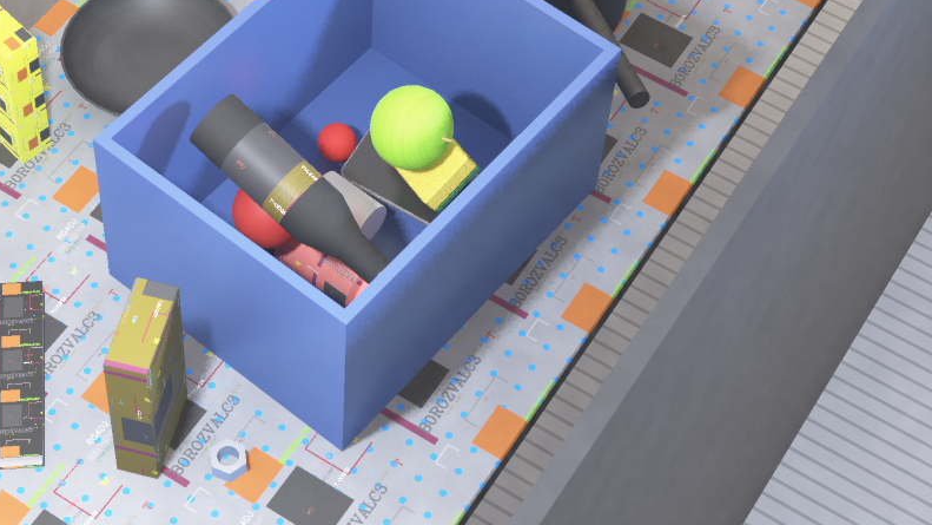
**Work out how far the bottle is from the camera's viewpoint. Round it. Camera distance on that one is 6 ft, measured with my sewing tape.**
6 ft

